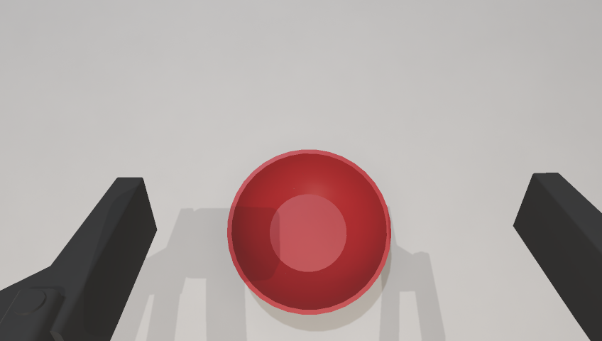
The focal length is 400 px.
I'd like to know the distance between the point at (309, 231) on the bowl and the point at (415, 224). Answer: Between the point at (309, 231) on the bowl and the point at (415, 224), the distance is 8.2 cm.
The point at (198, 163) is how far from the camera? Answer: The point at (198, 163) is at a depth of 31.8 cm.
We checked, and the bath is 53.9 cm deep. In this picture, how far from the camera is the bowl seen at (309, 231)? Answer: The distance between the lens and the bowl seen at (309, 231) is 30.2 cm.
